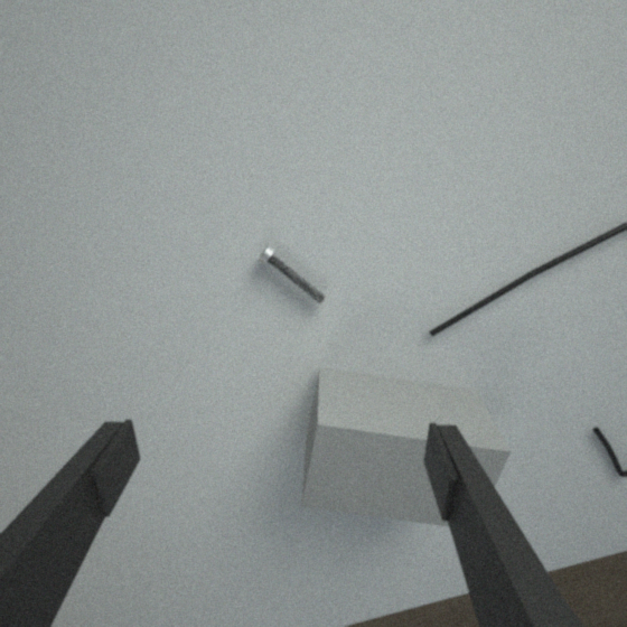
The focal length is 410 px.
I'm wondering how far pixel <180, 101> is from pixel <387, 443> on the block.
7.8 in
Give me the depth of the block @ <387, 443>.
8.2 in
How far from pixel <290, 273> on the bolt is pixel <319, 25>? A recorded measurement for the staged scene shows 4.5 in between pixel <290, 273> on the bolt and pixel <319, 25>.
4.5 in
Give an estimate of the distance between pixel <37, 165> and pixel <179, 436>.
7.2 in
